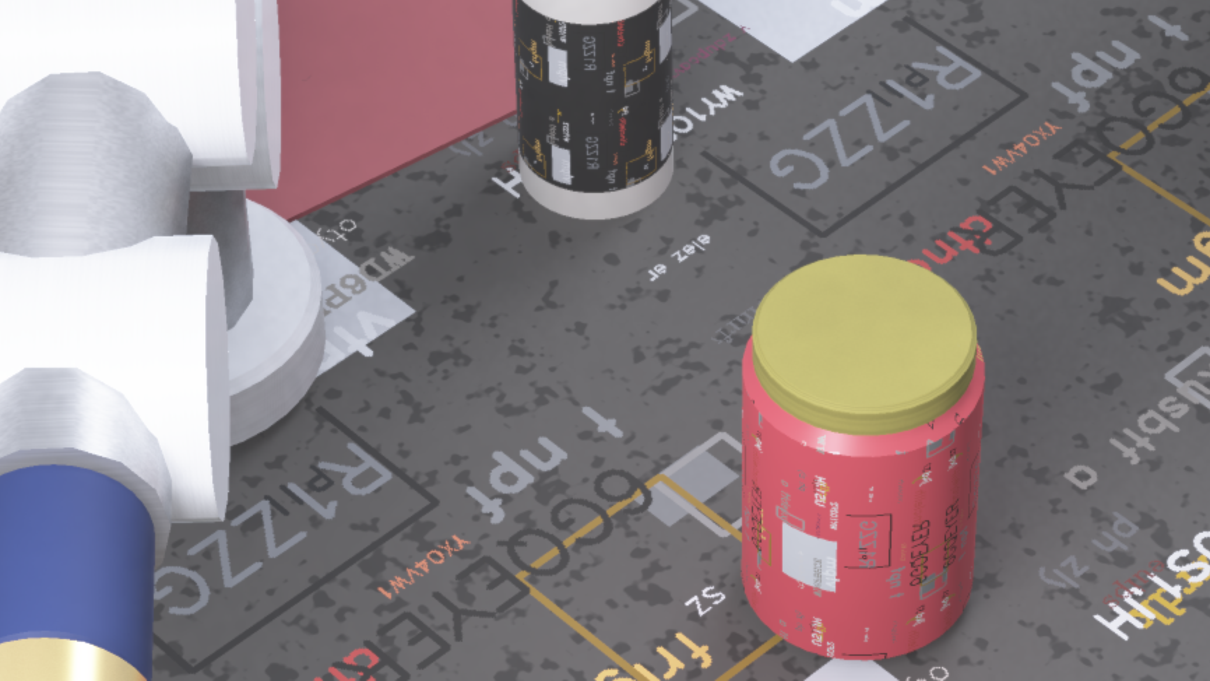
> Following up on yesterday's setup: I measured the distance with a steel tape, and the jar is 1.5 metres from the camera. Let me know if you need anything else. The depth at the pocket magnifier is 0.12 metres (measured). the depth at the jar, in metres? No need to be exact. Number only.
1.5
